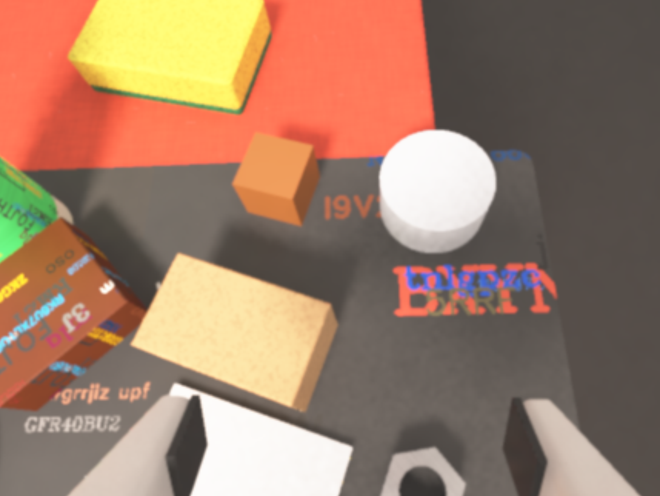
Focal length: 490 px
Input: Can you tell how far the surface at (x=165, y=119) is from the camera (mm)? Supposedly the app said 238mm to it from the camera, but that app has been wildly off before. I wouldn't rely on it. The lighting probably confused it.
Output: About 316mm
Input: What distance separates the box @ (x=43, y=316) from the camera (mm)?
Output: About 241mm
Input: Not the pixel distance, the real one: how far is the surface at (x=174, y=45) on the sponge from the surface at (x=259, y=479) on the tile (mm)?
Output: About 244mm
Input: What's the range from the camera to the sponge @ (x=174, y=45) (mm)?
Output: About 296mm
